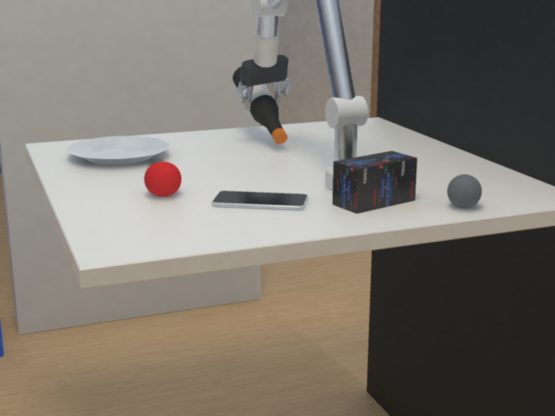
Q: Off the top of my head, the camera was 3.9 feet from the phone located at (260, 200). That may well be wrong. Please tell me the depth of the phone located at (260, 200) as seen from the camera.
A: approx. 4.7 feet
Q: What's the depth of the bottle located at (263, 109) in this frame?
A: approx. 6 feet
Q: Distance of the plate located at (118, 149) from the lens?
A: approx. 5.9 feet
